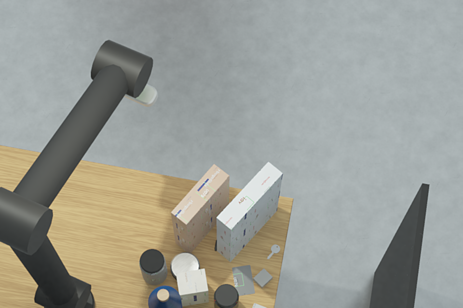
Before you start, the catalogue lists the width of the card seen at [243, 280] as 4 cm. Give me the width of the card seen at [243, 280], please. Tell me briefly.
The width of the card seen at [243, 280] is 4 cm.

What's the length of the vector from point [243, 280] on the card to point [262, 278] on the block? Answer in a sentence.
As the crow flies, point [243, 280] on the card to point [262, 278] on the block is 4 cm.

